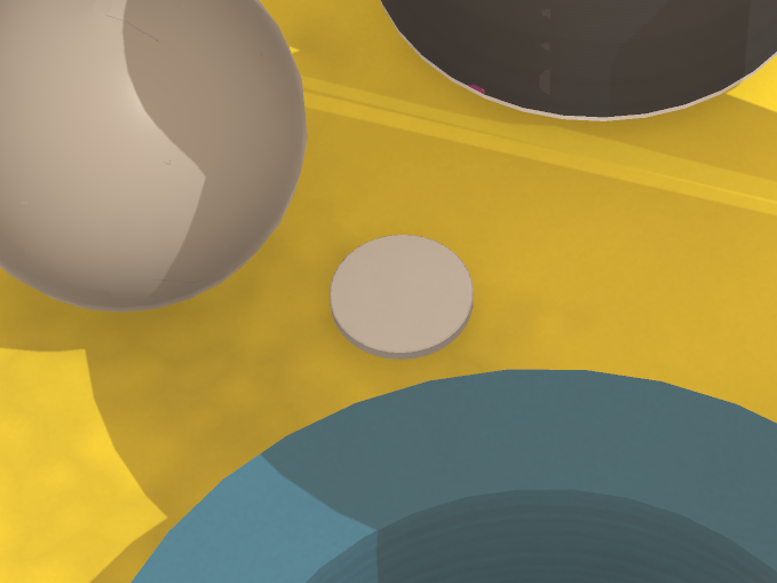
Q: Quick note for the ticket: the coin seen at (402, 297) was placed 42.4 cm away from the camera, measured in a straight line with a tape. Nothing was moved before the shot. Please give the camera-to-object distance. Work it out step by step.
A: Depth ≈ 42.4 cm, as given
There's nothing to calculate: the depth is 42.4 cm.
